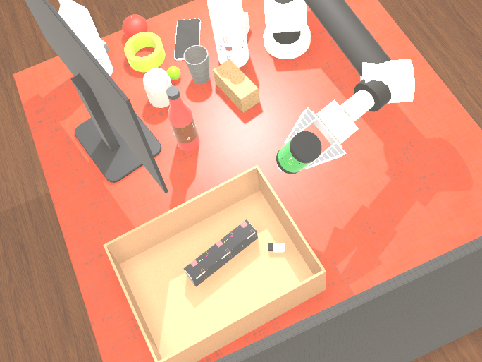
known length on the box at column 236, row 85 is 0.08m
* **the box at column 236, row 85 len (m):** 0.08
